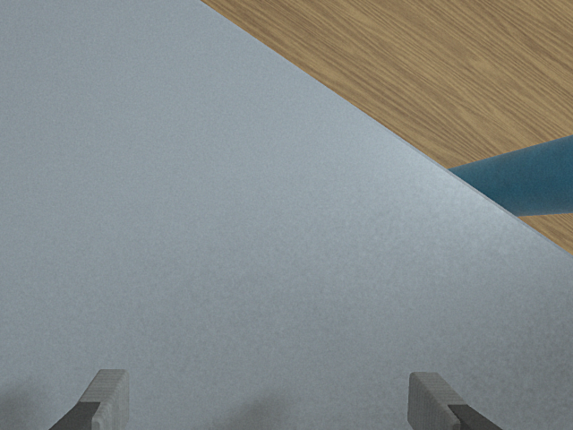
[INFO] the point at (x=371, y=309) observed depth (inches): 7.7
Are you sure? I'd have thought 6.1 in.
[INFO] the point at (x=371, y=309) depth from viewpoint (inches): 7.7
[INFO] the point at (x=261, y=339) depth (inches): 7.4
